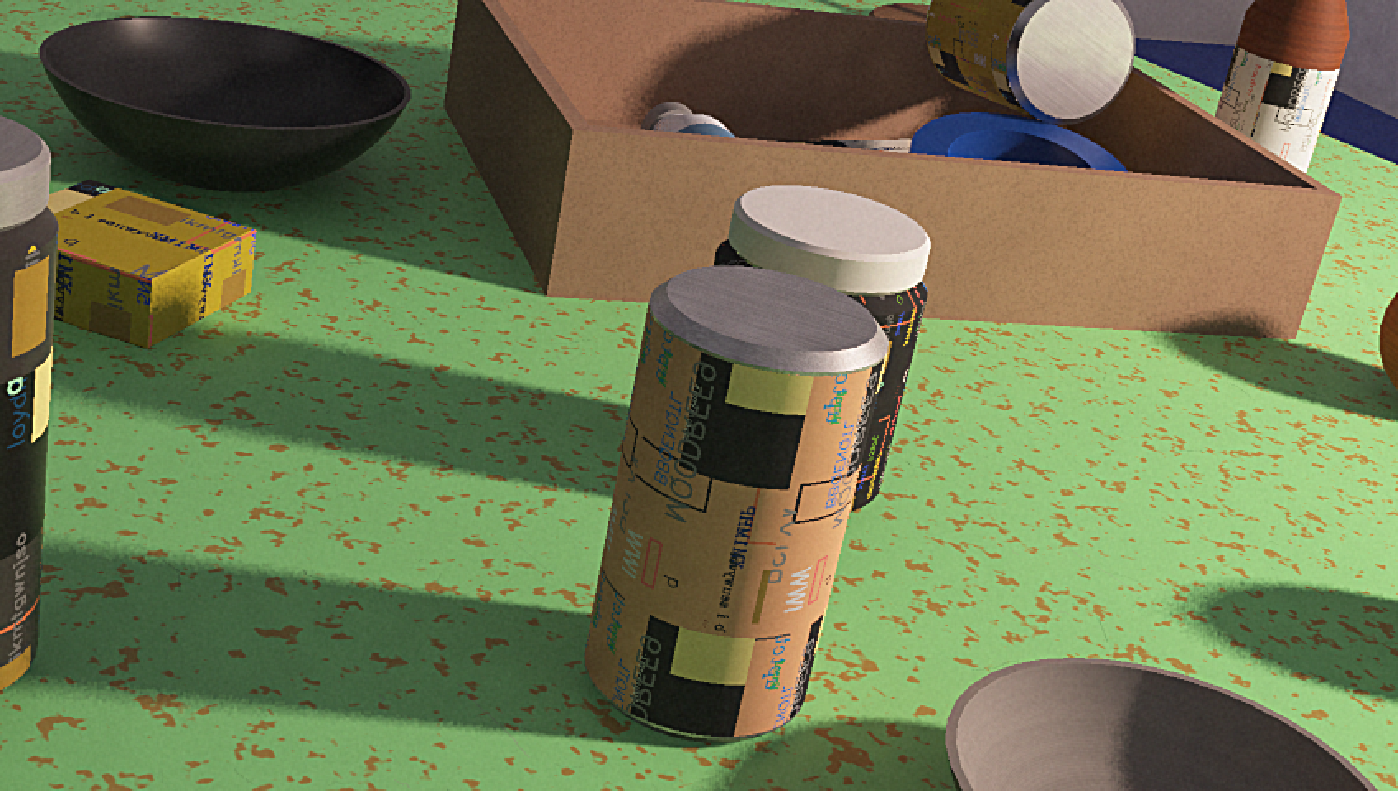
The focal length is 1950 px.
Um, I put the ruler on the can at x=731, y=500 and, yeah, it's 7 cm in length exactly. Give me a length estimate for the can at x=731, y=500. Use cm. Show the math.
True span = 7.0 cm (from the question)
So the length is 7.0 cm.
